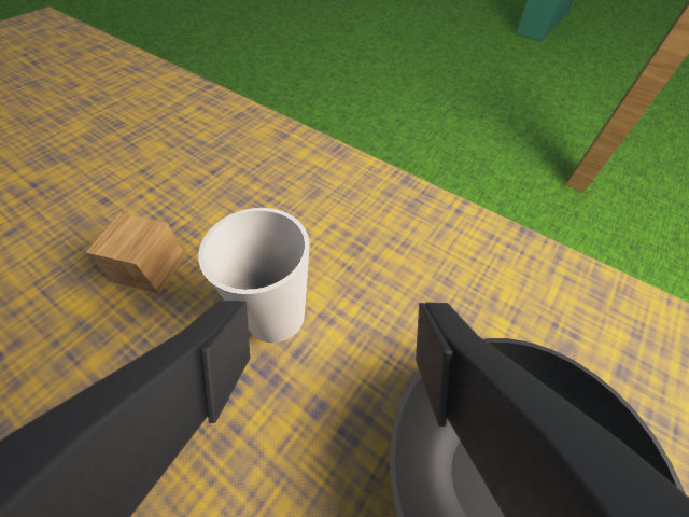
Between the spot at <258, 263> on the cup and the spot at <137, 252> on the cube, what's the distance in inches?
3.8

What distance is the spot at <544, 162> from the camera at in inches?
56.5

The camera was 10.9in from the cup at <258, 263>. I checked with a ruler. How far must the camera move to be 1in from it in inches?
9.9

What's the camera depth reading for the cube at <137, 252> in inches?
11

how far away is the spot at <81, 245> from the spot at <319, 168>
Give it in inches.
9.9

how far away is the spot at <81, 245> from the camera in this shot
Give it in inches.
13.3

